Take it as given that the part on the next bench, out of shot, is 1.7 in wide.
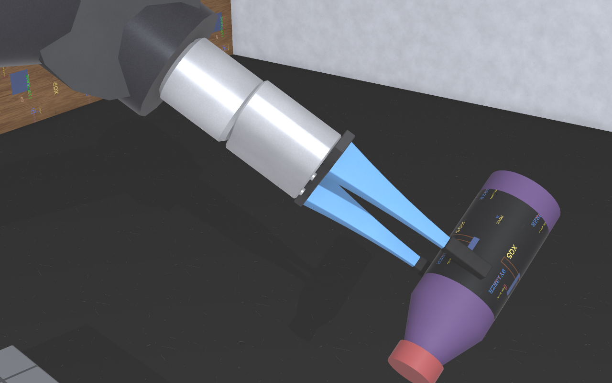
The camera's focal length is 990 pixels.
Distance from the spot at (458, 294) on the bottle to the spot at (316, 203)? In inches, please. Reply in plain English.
Somewhere around 4.3 in.

